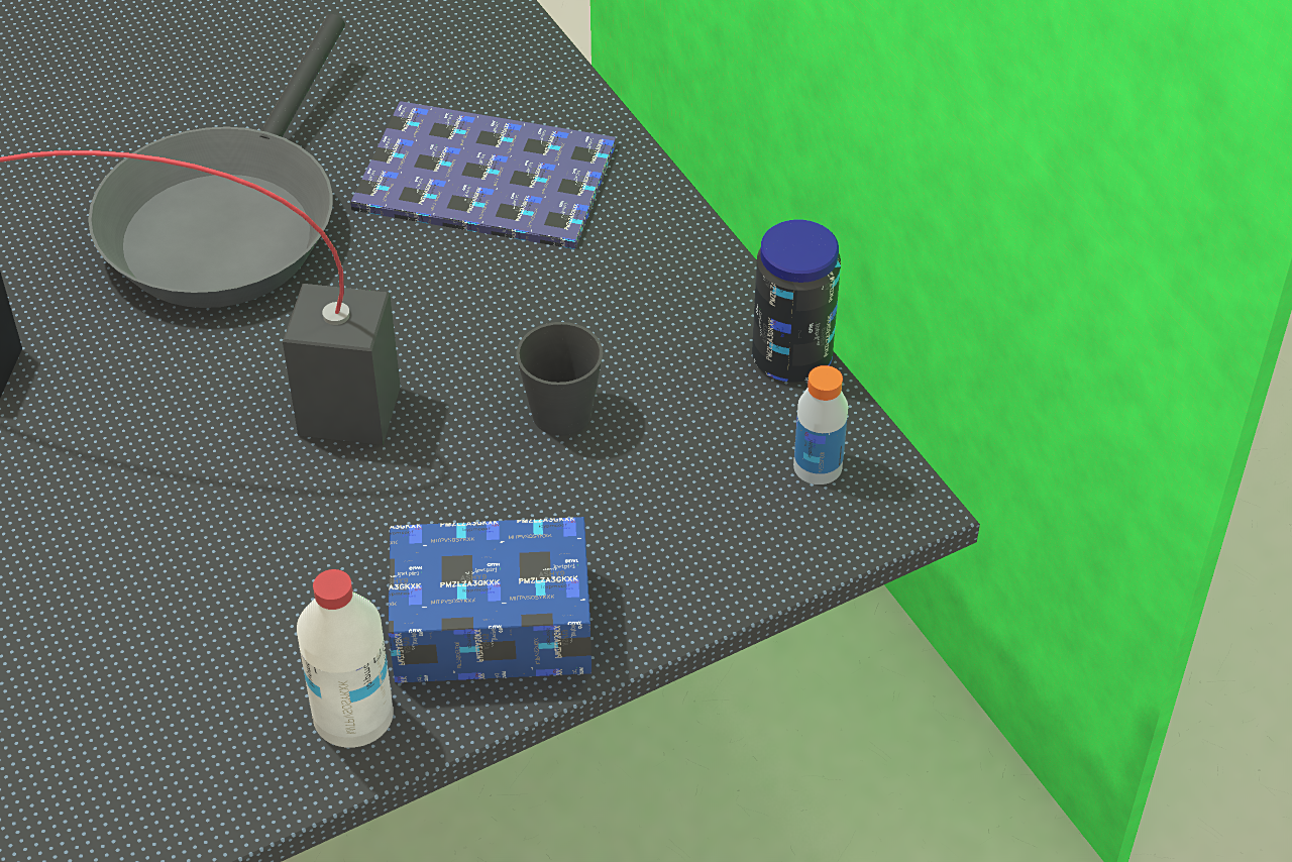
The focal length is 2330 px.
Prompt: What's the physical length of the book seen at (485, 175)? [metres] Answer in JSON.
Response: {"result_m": 0.24}

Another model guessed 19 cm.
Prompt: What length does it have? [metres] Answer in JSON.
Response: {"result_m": 0.24}

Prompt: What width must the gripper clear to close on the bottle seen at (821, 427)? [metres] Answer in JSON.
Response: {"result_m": 0.04}

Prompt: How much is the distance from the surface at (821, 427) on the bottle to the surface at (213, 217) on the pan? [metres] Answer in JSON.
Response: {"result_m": 0.69}

